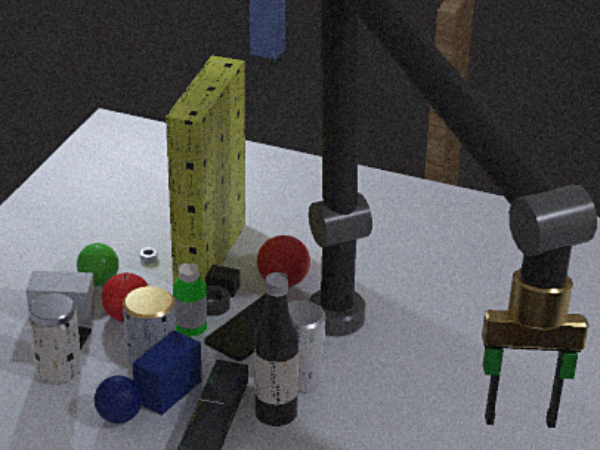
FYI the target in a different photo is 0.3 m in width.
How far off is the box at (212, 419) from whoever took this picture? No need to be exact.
2 m
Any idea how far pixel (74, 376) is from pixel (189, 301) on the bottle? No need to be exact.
0.2 m
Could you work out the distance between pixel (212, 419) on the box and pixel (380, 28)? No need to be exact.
0.6 m
